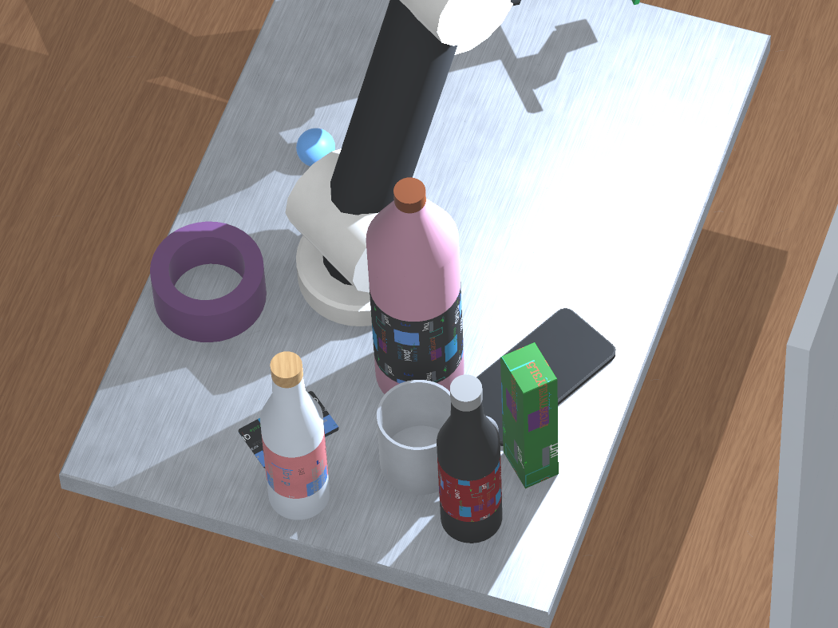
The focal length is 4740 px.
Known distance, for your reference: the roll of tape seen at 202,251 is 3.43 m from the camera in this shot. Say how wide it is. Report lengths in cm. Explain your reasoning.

Depth ≈ 343.0 cm (given)
Edge pixels: (152, 288), (264, 275)
Apparent span = sqrt((264 - 152)^2 + (288 - 275)^2) = 113 px
Real span = depth * apparent span / focal length = 343.0 * 113 / 4740 = 8.2 cm
